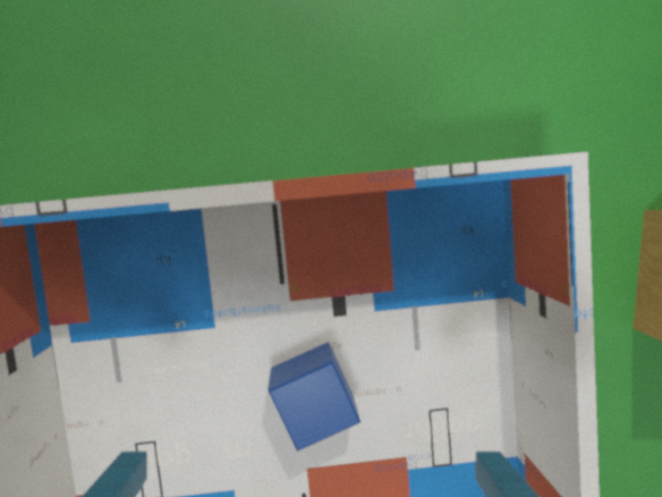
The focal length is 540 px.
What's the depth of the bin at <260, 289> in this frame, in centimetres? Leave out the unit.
24.8
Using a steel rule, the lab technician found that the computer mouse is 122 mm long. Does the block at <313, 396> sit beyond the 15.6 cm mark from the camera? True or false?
True
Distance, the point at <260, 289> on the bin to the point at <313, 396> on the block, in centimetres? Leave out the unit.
5.5
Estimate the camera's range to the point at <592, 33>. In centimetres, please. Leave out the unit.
24.7
